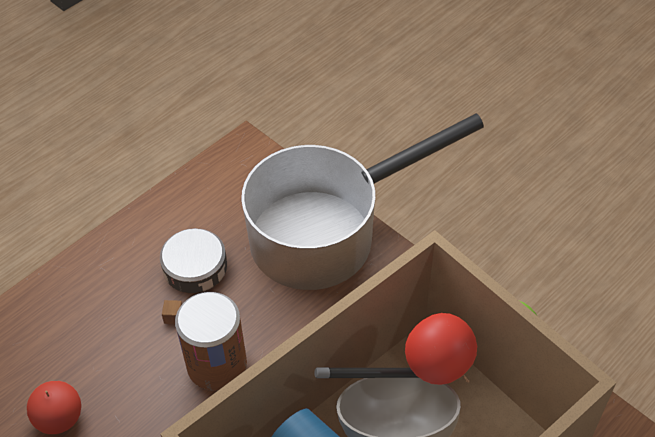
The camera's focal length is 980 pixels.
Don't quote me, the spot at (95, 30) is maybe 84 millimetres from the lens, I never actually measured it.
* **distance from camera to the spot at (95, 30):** 2547 millimetres
